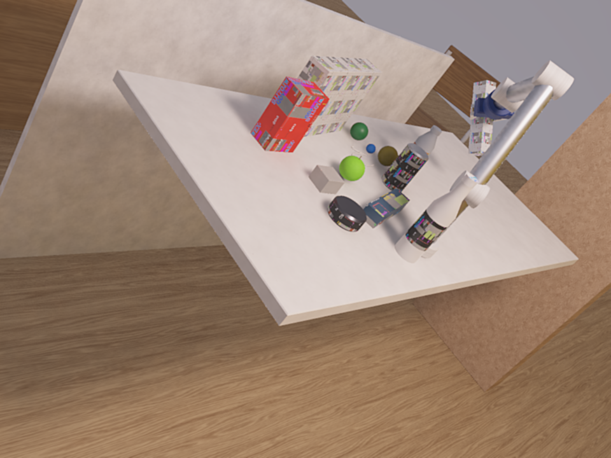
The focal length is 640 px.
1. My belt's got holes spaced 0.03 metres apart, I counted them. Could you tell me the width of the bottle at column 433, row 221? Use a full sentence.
The physical width of the bottle at column 433, row 221 comes out to 0.06 metres.
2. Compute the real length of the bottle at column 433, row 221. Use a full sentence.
The true length of the bottle at column 433, row 221, not its pixel size, is 0.24 metres.
